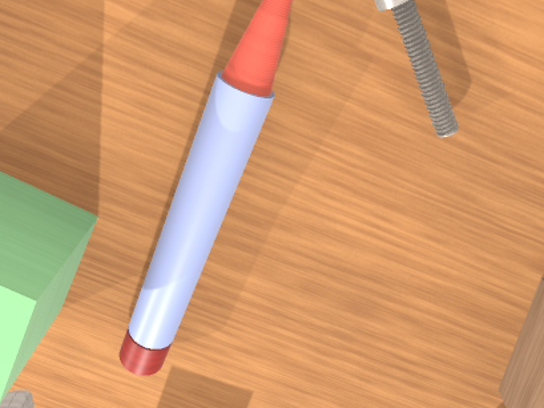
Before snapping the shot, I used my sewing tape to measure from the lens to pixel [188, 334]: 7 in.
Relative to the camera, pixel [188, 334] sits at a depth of 7 in.
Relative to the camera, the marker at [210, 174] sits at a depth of 5 in.
